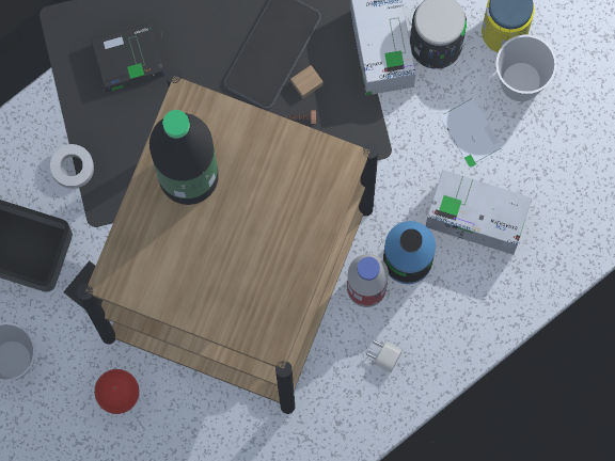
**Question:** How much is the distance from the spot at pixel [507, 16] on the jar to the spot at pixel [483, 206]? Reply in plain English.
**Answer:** Around 0.26 meters, point to point.

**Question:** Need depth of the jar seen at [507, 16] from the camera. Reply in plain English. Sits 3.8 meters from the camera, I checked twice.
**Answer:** Using the given value, 3.8 meters.

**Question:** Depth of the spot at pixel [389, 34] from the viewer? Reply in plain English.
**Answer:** 3.87 meters from the camera.

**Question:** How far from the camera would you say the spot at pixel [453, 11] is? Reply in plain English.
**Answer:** 3.81 meters.

